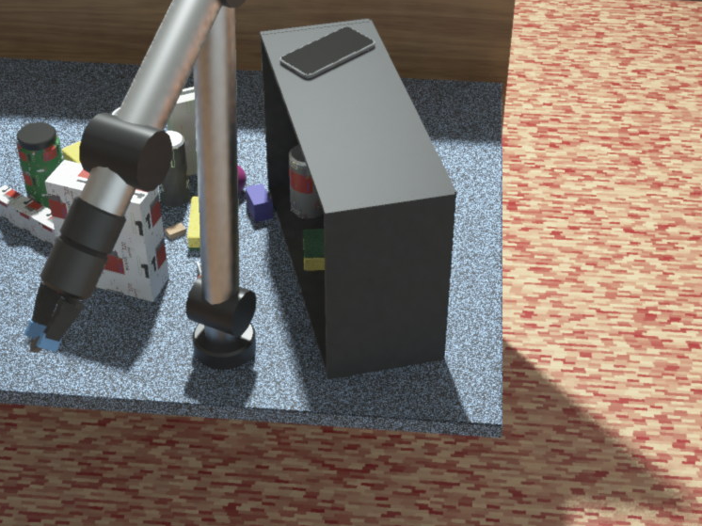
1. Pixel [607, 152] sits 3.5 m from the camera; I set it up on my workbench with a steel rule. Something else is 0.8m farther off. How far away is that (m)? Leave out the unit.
4.3
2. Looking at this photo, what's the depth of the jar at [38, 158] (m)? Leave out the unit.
2.13
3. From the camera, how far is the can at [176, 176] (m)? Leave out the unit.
2.18
